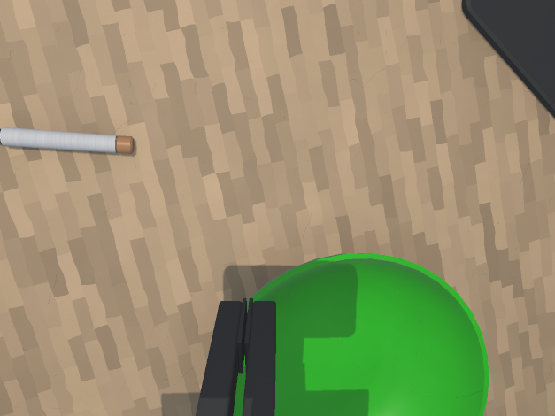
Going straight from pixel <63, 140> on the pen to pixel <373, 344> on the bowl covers 22.7 centimetres.
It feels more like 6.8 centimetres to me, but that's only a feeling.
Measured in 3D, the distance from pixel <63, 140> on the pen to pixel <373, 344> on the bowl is 22.7 centimetres.
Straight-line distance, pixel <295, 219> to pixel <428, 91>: 11.8 centimetres.
